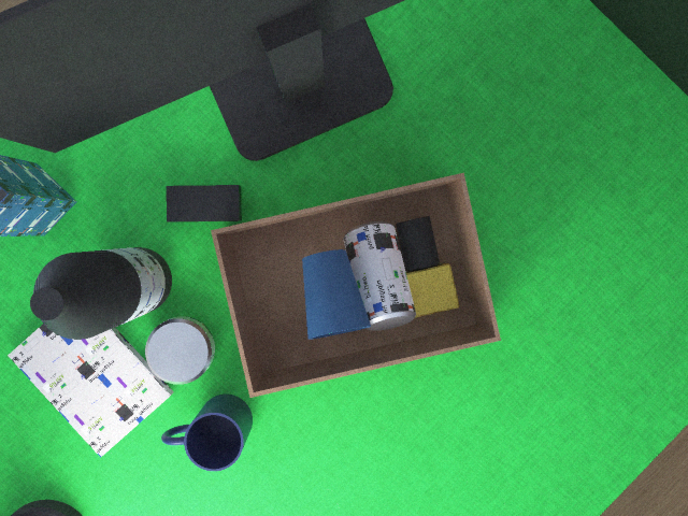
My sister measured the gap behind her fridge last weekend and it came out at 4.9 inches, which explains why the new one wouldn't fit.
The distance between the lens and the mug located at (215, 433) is 38.5 inches.
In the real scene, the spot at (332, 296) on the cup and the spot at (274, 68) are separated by 10.1 inches, point to point.
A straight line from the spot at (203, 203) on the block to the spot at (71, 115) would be 10.1 inches long.
